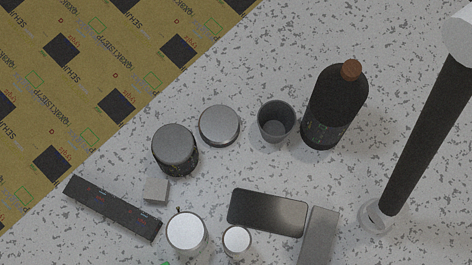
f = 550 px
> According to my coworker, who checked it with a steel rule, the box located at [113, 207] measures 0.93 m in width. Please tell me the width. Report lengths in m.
I think there's been a mix-up: it looks like 0.044 m, not 0.93 m.
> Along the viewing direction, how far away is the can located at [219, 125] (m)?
1.105 m
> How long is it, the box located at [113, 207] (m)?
0.203 m
